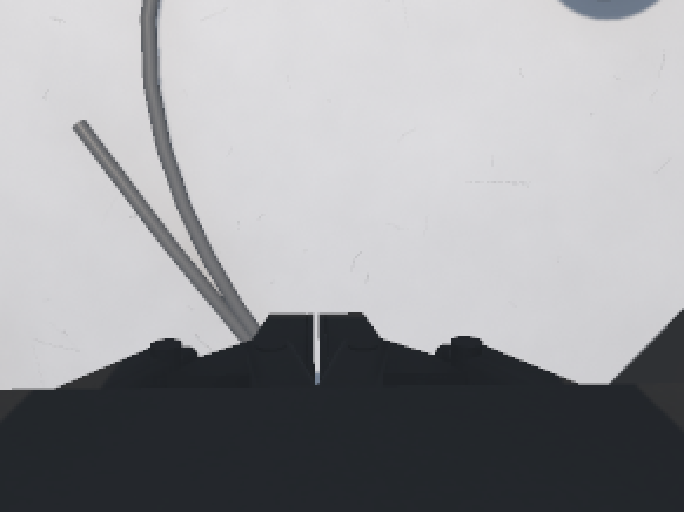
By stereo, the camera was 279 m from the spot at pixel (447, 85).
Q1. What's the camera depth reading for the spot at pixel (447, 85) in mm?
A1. About 279 mm, going by the photo. Is 279 m a typo?

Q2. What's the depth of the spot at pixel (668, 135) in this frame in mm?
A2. 290 mm

